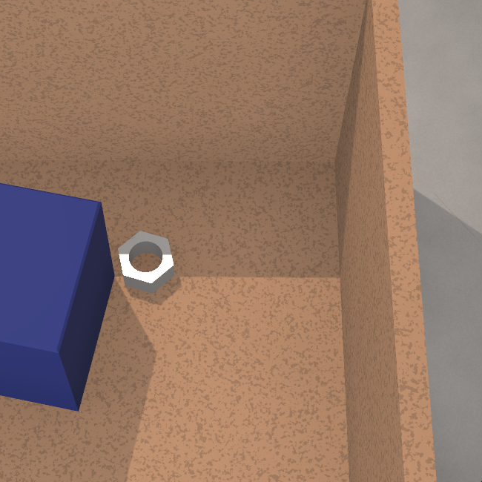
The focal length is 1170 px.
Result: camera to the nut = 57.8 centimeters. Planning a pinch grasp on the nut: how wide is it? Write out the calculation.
Distance: about 57.8 cm (as stated)
Opposite edges: (122, 267), (171, 257)
Size in pixels = sqrt((171 - 122)^2 + (267 - 257)^2) = 50 px
True size = distance * size in pixels / focal length = 57.8 * 50 / 1170 = 2.5 cm
